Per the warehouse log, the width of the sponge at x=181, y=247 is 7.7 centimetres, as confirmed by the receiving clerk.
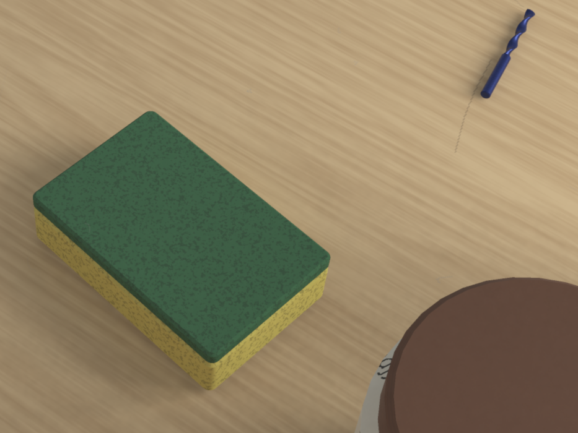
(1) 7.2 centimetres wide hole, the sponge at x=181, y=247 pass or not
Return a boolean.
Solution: false
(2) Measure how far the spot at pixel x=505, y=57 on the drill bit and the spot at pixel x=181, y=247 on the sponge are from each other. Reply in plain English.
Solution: A string stretched from the spot at pixel x=505, y=57 on the drill bit to the spot at pixel x=181, y=247 on the sponge would measure 21.3 centimetres.
